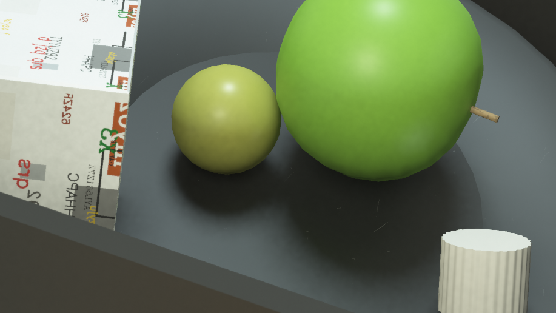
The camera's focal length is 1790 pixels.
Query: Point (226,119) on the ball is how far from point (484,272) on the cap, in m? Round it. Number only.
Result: 0.1
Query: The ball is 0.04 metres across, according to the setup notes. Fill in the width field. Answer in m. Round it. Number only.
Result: 0.04
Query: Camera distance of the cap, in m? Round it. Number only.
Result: 0.61
